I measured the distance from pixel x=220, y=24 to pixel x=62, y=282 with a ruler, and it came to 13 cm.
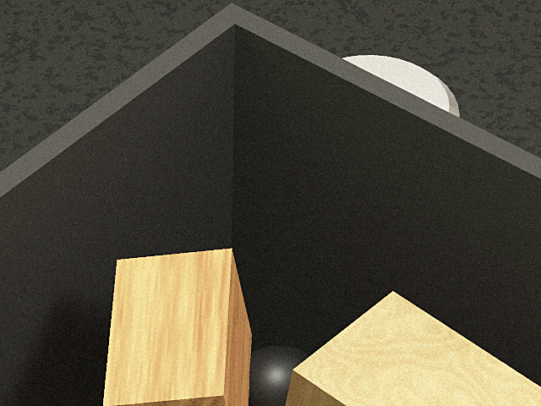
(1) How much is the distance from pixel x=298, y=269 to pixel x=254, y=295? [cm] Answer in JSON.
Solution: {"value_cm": 4}
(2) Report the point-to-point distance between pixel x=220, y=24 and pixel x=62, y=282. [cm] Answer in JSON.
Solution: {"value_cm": 13}
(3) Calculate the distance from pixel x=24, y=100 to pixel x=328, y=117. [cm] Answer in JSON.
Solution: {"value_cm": 32.4}
